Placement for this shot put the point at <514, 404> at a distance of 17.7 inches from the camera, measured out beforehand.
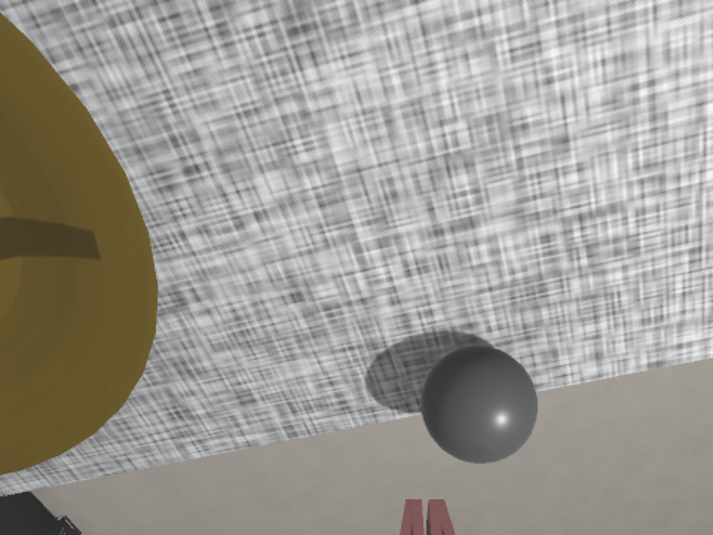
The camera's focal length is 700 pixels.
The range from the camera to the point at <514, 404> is 17.7 inches.
